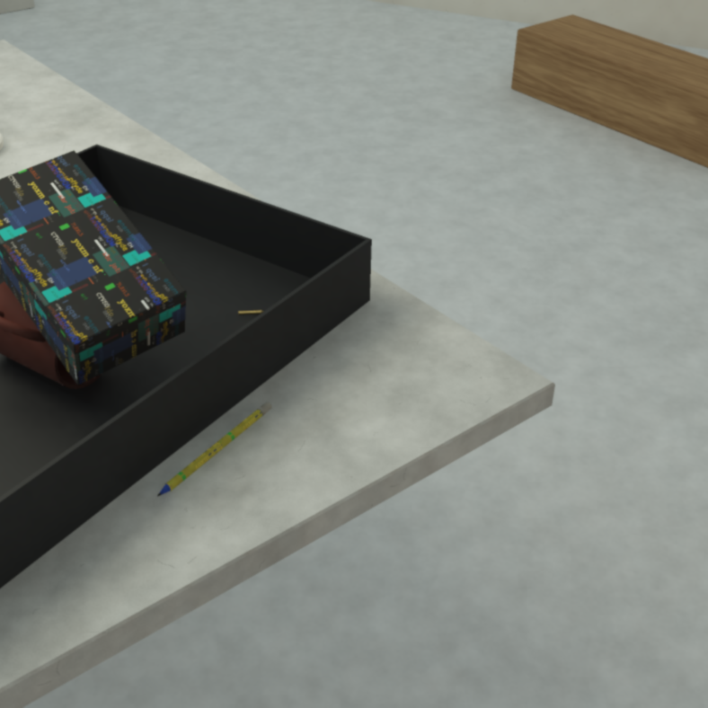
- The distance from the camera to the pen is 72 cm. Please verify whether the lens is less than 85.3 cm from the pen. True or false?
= true
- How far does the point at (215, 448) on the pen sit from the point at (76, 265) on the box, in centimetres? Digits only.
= 16
